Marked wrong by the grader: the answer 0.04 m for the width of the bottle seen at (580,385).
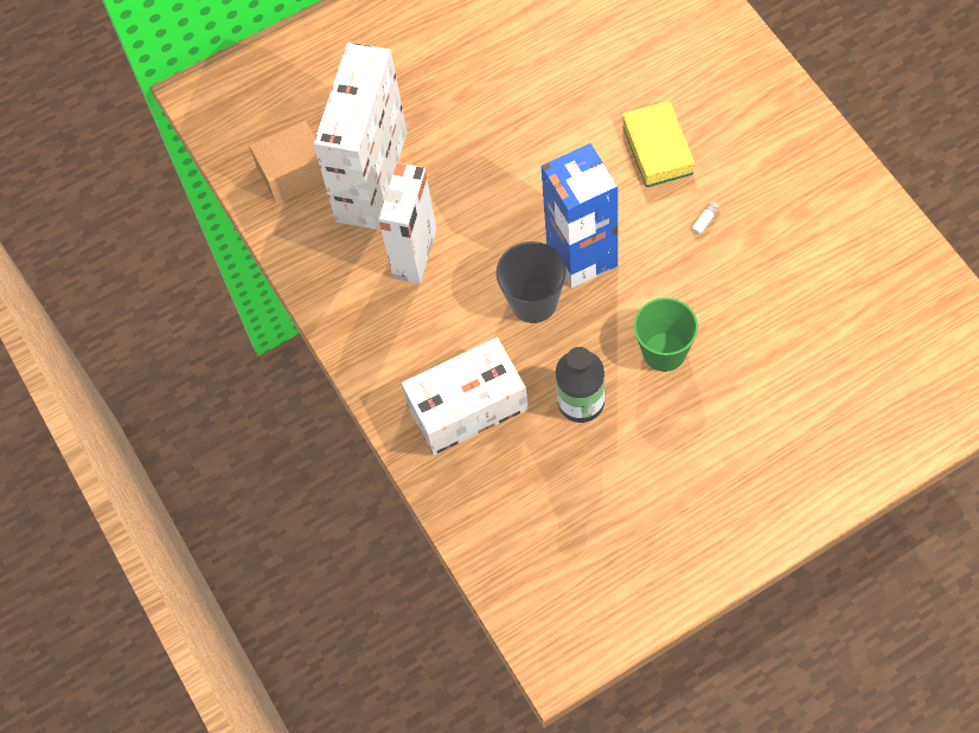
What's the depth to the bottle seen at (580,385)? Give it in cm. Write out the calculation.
Real size ≈ 5.7 cm
Endpoints: (556, 384), (603, 384)
Size in pixels = 603 − 556 = 47 px
Focal length ≈ 1750 px
Distance from the camera = focal length × real size ÷ size in pixels = 1750 × 5.7 ÷ 47 = 212.2 cm
